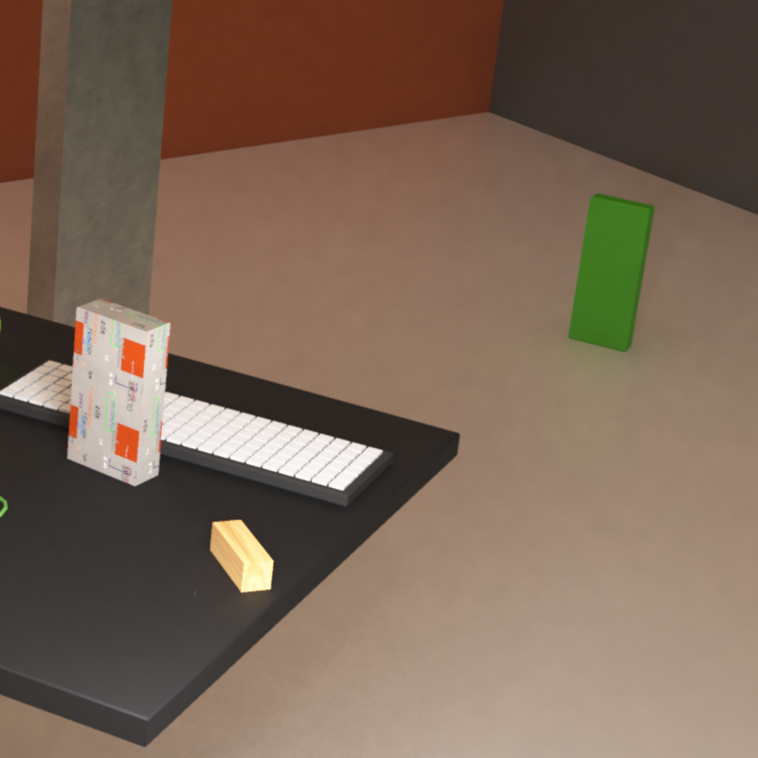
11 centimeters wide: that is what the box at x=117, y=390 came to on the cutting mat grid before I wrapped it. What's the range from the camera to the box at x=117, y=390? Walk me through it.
Actual span ≈ 11.0 cm (as stated)
Edges: (72, 388), (164, 396)
Span in pixels = √((164 − 72)² + (396 − 388)²) = 92 px
Focal length ≈ 2140 px
Depth = focal length × actual span ÷ span in pixels = 2140 × 11.0 ÷ 92 = 255.9 cm
